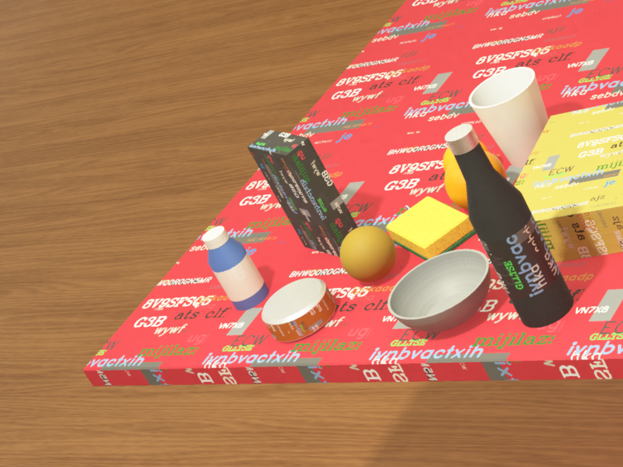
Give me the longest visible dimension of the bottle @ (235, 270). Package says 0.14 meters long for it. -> 0.14 meters
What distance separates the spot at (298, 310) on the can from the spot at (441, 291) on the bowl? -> 0.23 meters
